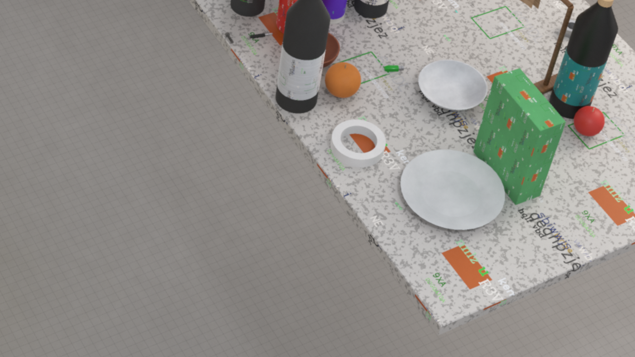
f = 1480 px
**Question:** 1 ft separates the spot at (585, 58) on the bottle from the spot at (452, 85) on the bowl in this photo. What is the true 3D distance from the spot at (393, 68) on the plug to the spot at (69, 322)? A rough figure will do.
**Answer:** around 4 ft

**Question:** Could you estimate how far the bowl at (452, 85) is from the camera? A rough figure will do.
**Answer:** around 11 ft

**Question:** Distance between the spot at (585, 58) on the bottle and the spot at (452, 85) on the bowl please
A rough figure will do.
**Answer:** 1 ft

